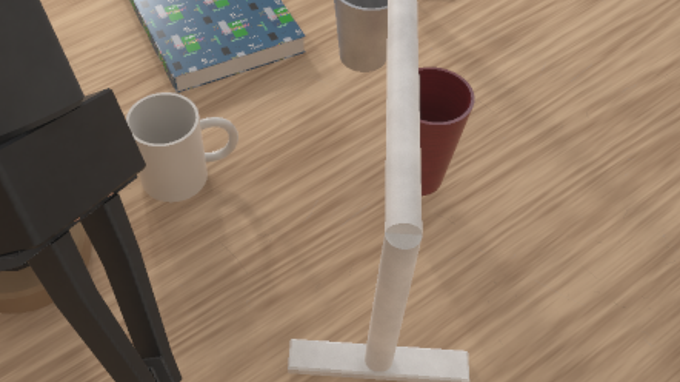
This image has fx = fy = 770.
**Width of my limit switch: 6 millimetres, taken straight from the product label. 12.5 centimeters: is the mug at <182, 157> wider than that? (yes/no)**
No.

